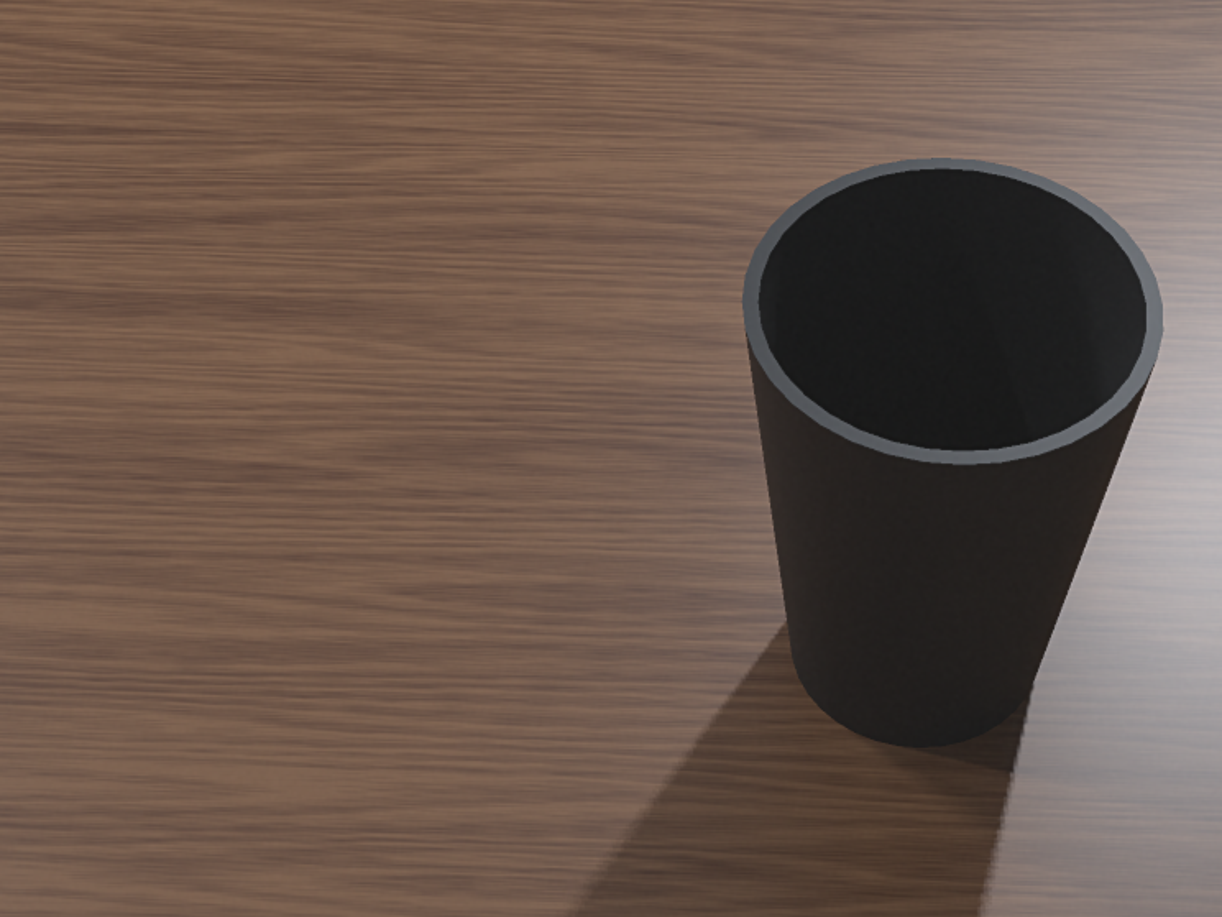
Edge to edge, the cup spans 7.1 cm.
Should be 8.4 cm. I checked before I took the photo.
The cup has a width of 8.4 cm.
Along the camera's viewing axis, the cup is 61.3 cm out.
